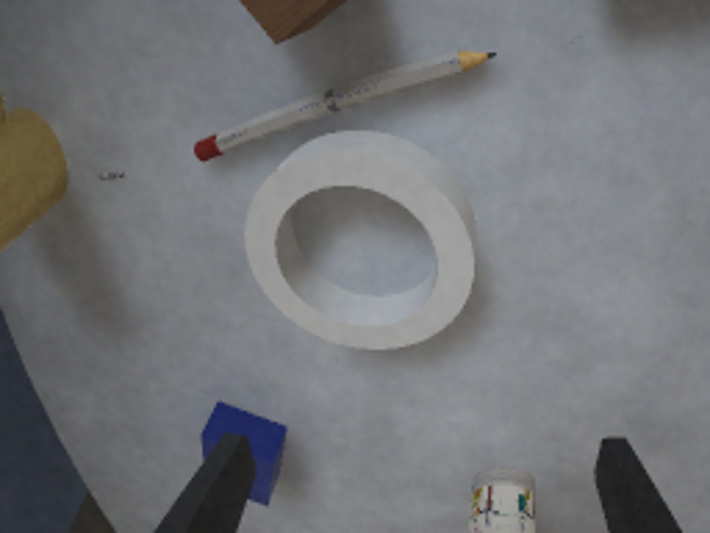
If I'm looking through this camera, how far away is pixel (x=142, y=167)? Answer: 0.253 m.
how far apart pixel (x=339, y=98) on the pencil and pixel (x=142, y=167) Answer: 0.124 m.
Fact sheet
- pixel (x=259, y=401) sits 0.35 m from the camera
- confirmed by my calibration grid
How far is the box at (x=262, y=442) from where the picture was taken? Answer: 0.344 m.
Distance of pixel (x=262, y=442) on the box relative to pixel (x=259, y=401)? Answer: 0.031 m.
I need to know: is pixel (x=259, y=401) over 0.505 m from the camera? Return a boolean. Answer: False
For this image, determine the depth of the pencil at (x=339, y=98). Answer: 0.198 m.
